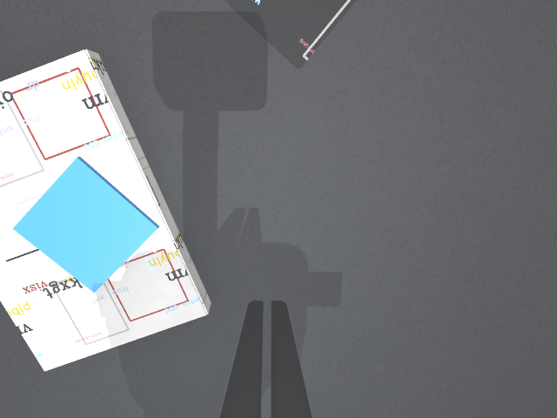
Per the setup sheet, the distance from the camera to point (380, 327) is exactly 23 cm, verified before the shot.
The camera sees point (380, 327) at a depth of 23 cm.
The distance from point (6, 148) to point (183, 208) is 9 cm.
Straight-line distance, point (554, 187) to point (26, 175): 29 cm.
